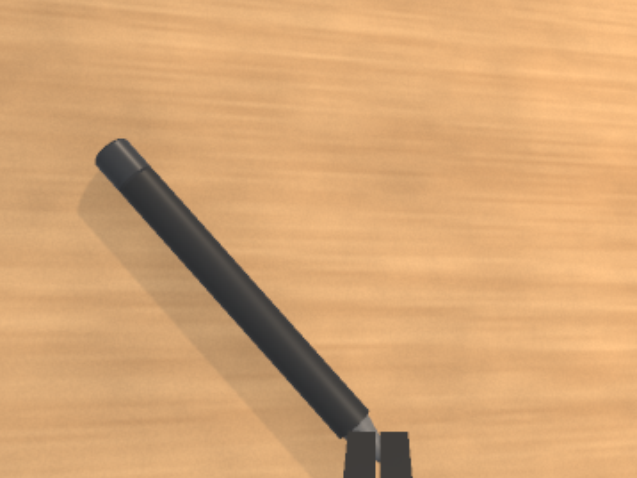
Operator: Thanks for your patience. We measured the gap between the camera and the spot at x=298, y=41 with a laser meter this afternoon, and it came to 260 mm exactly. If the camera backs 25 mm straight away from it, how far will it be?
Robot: 285 mm
